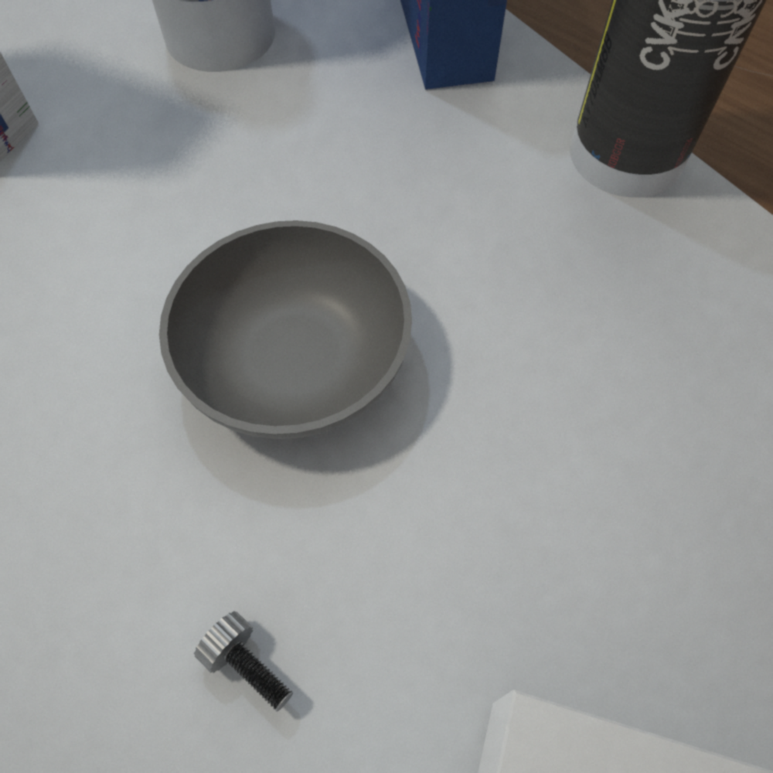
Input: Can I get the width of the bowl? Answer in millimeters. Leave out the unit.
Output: 95
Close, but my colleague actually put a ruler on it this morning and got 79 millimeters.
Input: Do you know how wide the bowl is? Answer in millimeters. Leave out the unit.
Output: 79
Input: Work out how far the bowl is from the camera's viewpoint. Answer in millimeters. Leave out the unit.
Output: 257
